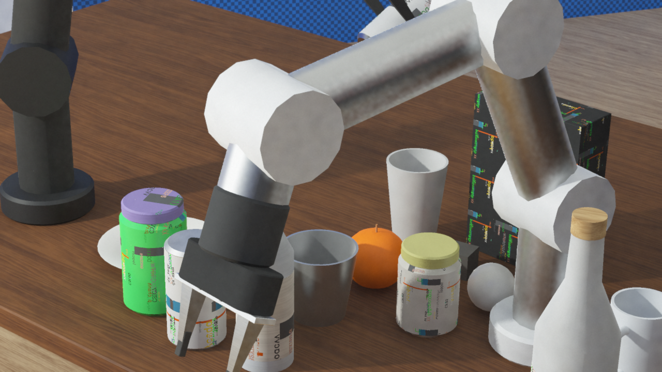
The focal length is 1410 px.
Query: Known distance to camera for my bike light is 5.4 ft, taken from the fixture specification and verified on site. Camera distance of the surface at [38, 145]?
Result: ~6 ft.
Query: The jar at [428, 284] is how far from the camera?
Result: ~5.1 ft.
